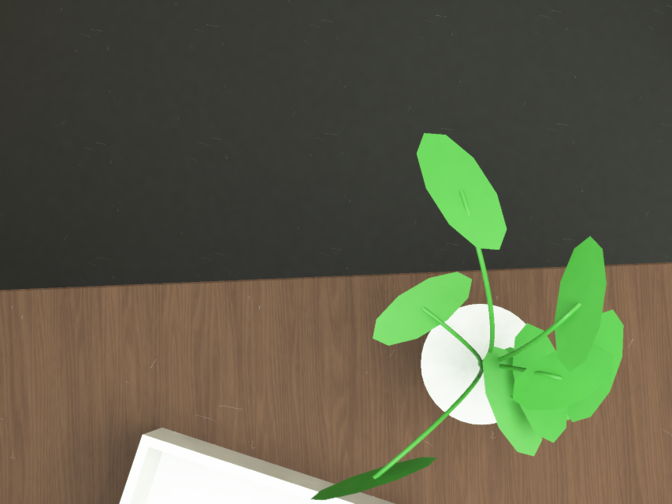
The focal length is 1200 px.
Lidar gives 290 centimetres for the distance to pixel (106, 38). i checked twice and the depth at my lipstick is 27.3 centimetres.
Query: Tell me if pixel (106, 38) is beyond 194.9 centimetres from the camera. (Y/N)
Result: Y
